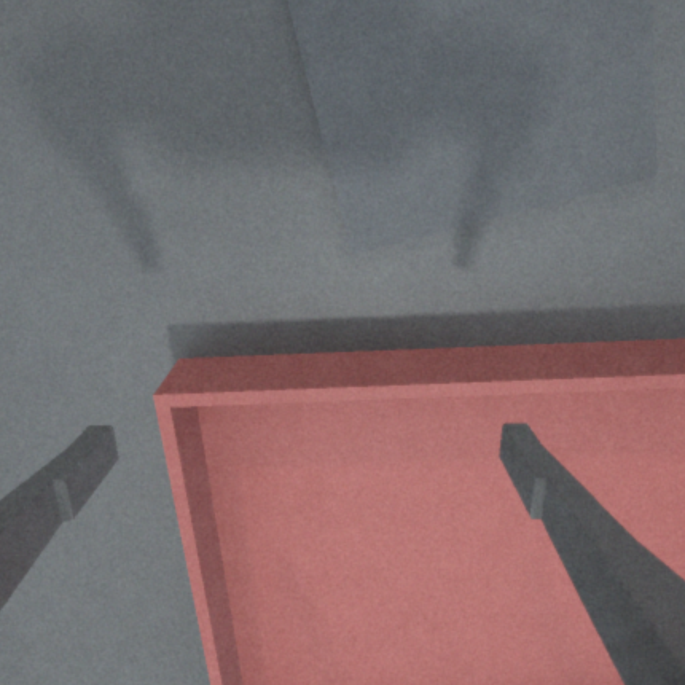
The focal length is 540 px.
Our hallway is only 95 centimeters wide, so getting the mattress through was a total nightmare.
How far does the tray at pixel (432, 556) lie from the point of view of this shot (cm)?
24 centimeters, roughly.
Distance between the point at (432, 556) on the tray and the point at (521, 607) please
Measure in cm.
Around 5 centimeters, point to point.
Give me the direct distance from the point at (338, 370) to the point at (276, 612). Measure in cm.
My estimate is 14 centimeters.
